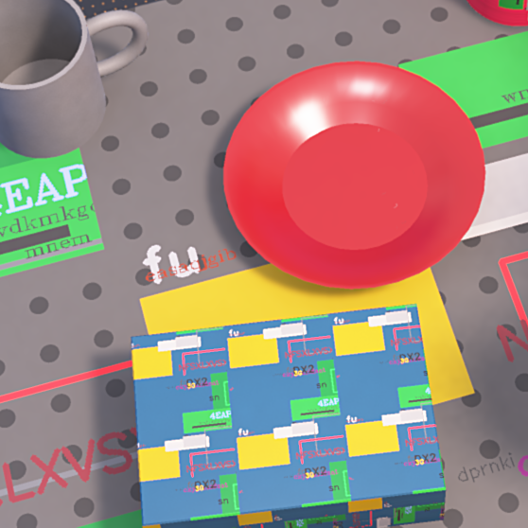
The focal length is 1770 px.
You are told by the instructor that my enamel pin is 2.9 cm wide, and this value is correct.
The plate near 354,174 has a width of 15.8 cm.
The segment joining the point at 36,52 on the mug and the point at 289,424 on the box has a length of 32 cm.
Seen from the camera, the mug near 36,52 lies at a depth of 113.4 cm.
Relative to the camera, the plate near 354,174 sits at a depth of 108.9 cm.
